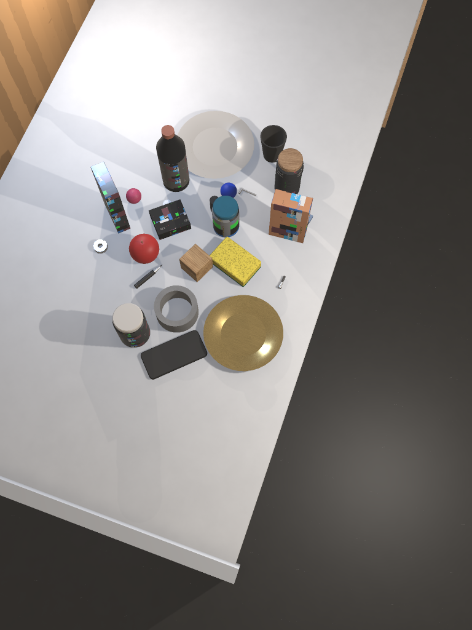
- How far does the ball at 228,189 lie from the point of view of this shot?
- about 1.76 m
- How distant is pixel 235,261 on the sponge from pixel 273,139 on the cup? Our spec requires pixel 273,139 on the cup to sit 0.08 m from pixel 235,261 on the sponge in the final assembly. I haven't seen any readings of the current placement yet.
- about 0.36 m
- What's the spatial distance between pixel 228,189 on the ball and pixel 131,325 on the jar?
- about 0.45 m
